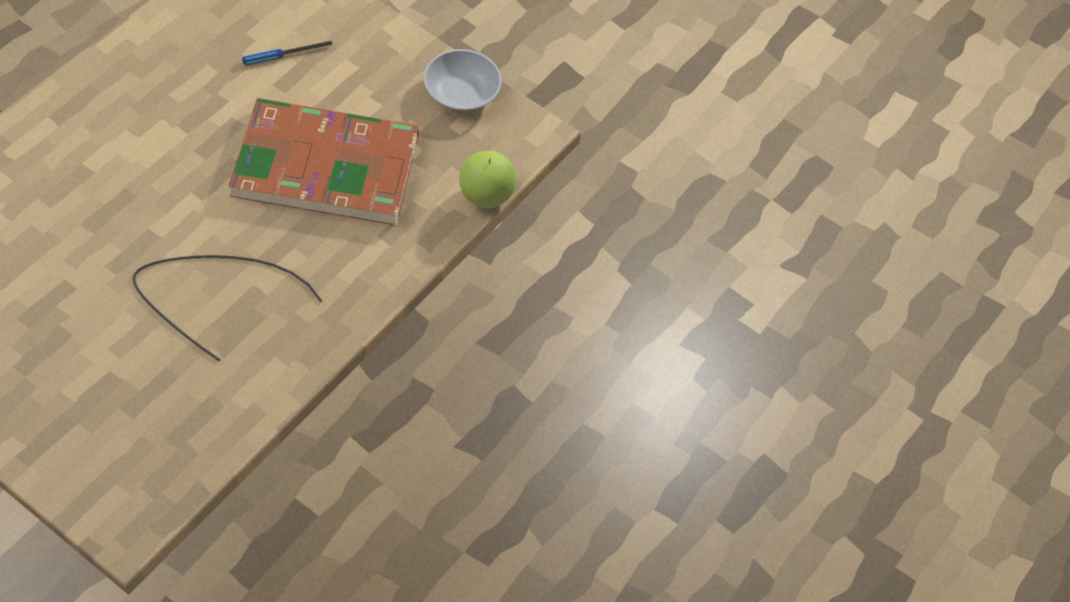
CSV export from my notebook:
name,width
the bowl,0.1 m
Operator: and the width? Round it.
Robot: 0.1 m
